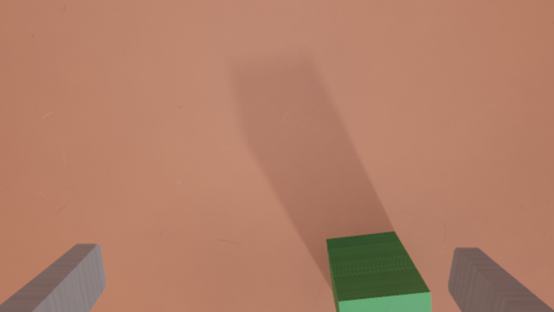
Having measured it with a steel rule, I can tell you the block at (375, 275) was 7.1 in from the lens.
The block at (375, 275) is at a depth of 7.1 in.
